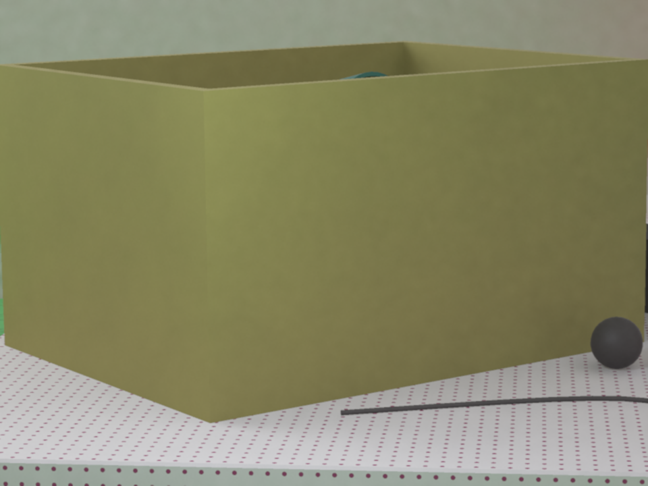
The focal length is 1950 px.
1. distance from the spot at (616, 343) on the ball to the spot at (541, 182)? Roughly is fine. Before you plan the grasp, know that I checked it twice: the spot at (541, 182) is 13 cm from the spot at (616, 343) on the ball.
13 cm.
